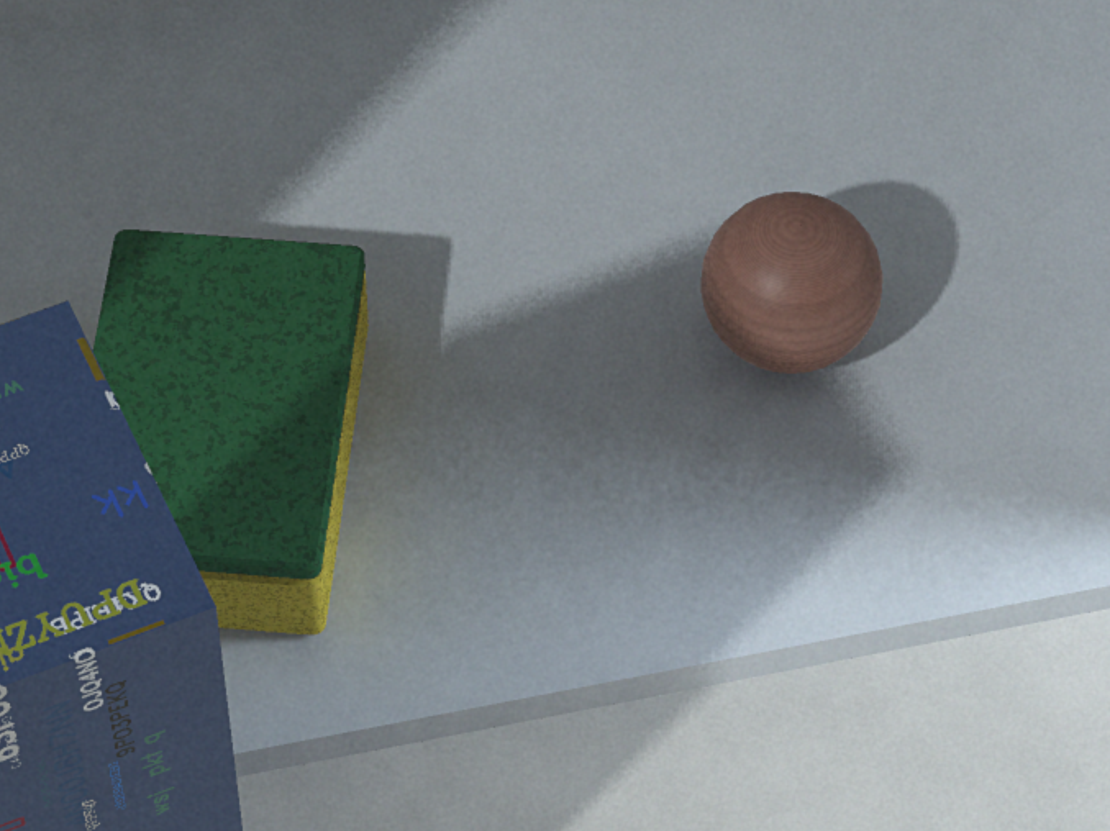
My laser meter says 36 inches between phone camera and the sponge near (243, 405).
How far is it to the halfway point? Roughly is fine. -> 18 inches
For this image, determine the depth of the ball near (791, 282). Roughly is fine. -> 36 inches
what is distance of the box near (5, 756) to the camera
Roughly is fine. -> 28 inches
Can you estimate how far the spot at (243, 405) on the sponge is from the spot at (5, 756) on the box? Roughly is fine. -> 9 inches
